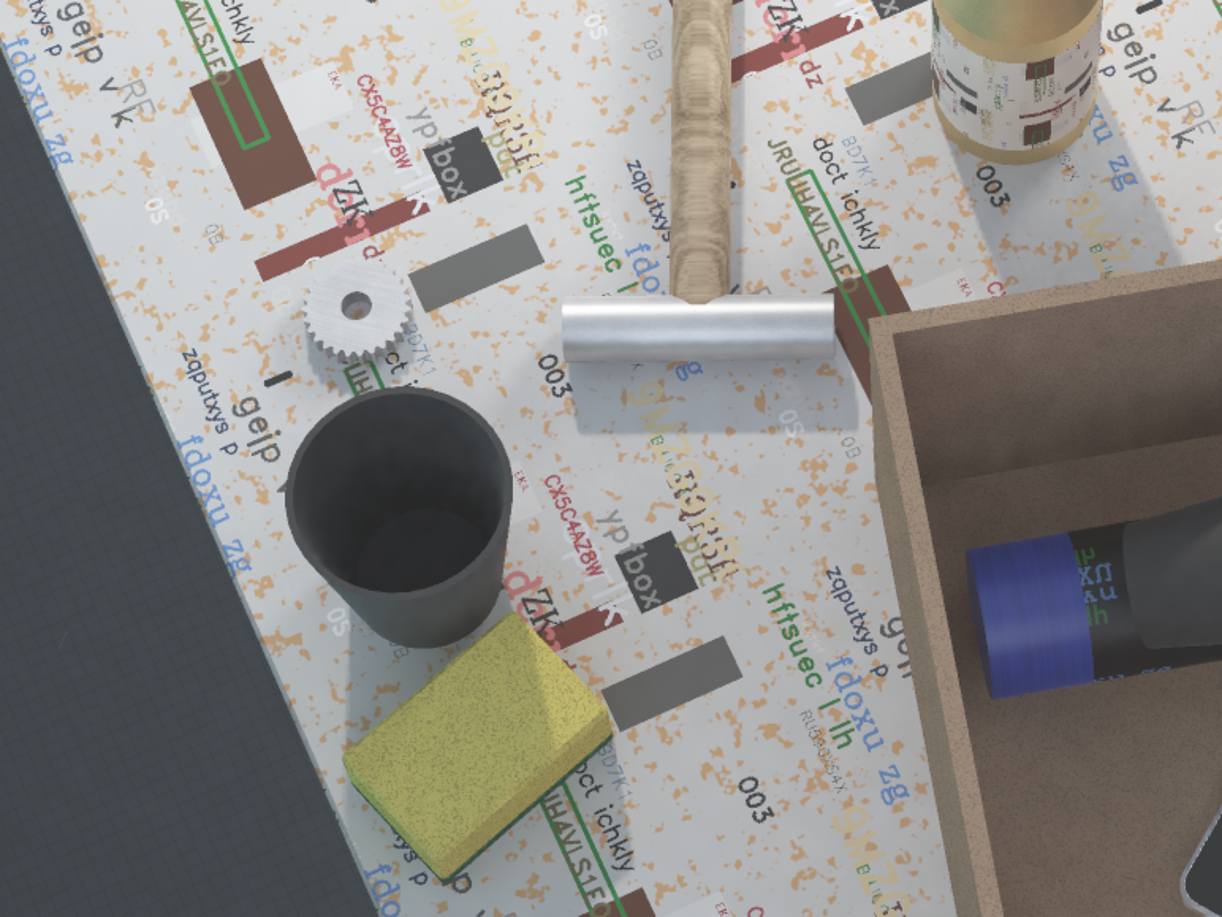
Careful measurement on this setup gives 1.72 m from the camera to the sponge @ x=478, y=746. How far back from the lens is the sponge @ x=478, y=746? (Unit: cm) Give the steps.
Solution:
Distance ≈ 172.0 cm (as stated)
There's nothing to calculate: the depth is 172.0 cm.
